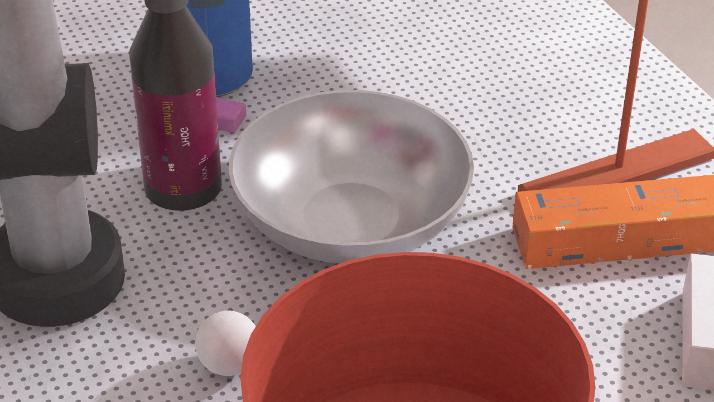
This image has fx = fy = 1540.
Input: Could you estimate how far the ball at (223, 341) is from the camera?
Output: ~99.6 cm.
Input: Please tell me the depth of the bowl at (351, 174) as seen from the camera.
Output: ~117.6 cm.
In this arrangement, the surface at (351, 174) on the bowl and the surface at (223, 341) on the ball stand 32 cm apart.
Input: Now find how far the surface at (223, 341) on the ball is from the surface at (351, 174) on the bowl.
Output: 32 cm.
